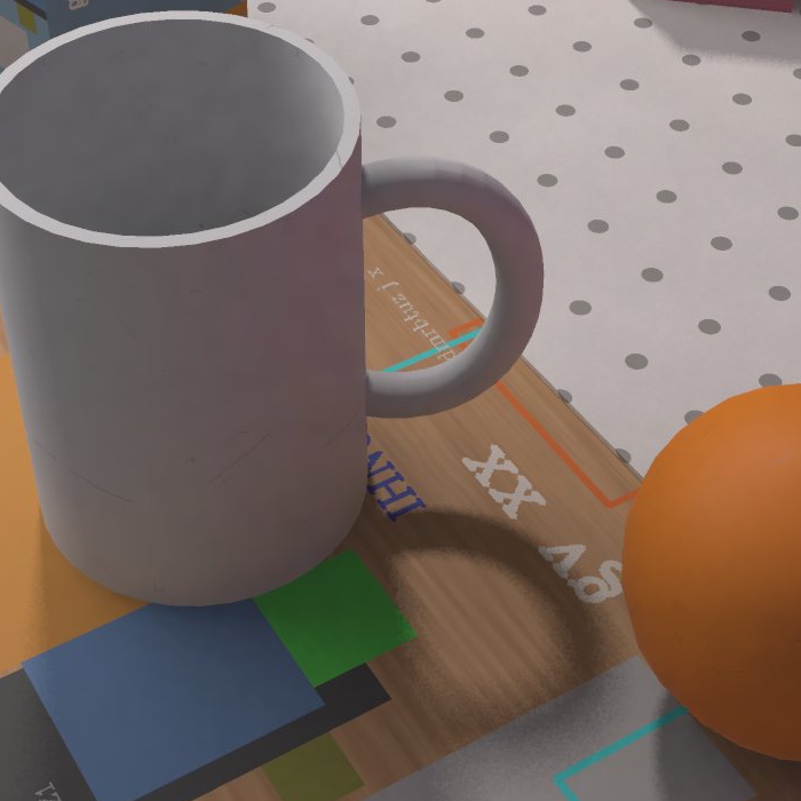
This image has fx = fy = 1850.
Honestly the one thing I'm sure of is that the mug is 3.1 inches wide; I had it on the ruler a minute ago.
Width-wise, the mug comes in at 3.1 inches.
